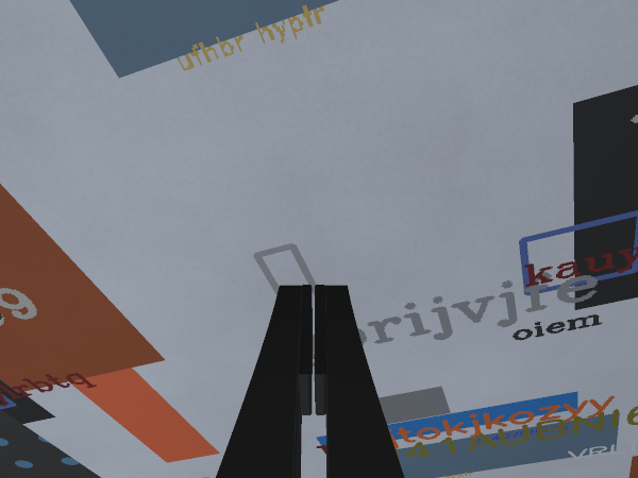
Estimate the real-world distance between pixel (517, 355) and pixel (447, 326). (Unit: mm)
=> 24 mm
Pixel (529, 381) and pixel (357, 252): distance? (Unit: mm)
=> 72 mm
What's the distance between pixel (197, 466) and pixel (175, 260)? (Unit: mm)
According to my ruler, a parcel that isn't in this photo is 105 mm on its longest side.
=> 101 mm
